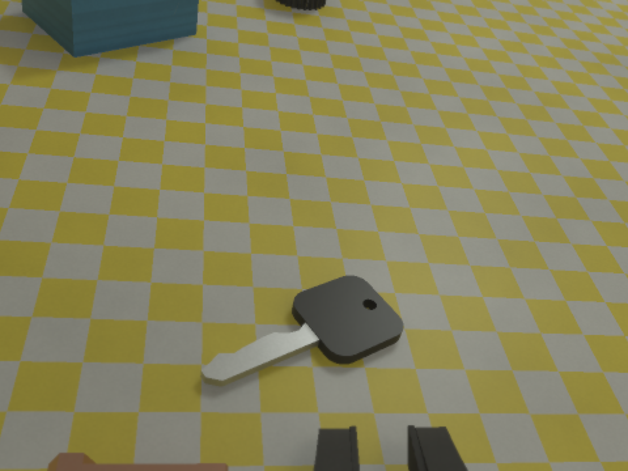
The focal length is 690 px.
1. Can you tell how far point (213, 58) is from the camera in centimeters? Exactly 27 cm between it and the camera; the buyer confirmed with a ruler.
27 cm
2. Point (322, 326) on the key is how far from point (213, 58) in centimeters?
approximately 14.3 cm
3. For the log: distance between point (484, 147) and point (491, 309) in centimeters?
approximately 8.6 cm
